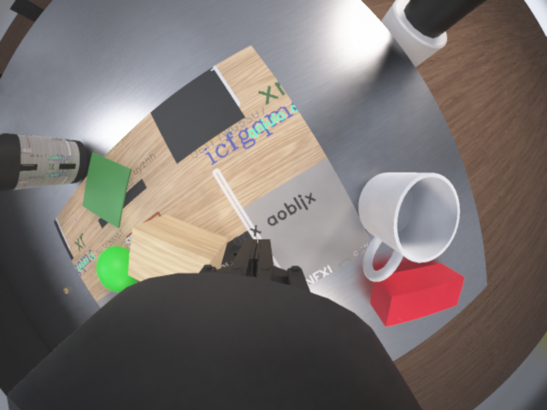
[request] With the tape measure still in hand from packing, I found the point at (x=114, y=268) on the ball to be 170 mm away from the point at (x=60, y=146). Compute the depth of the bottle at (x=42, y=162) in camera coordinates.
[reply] 144 mm
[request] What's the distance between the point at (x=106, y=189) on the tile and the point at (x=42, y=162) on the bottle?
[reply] 96 mm
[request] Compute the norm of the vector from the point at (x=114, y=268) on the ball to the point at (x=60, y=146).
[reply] 170 mm
